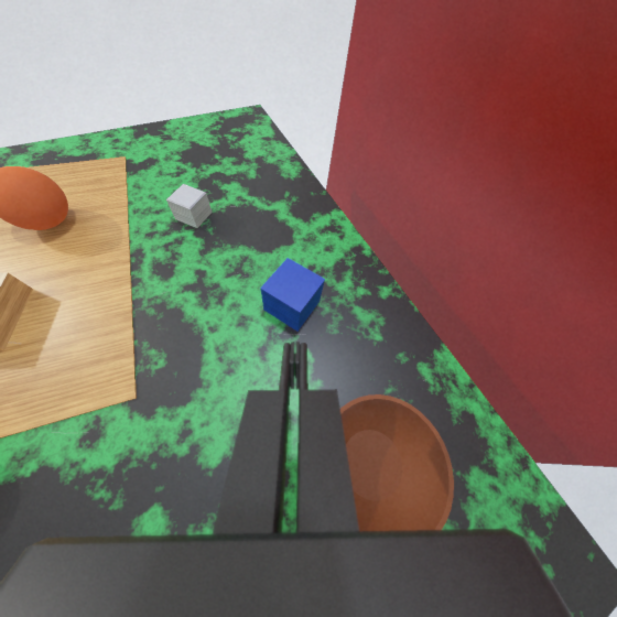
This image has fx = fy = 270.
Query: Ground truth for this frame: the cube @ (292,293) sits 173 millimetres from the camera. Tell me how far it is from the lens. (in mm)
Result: It's 173 millimetres.
